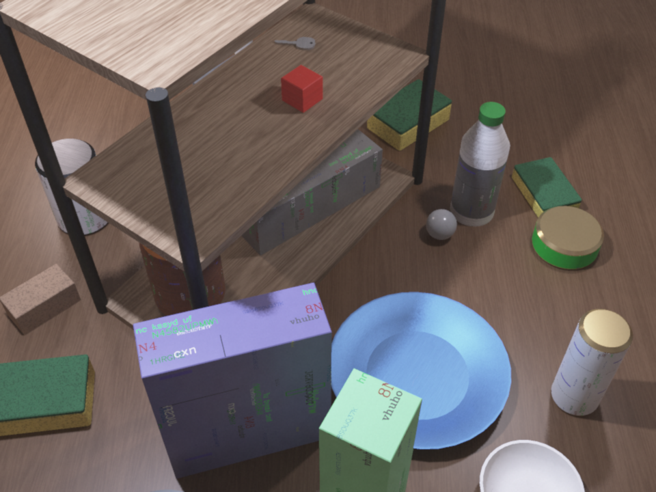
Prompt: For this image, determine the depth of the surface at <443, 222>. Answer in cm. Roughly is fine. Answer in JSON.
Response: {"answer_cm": 100}

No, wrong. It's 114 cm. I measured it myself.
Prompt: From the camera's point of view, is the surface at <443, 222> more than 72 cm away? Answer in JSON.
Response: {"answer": true}

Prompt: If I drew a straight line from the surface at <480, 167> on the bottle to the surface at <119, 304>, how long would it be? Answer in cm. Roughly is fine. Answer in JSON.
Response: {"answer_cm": 54}

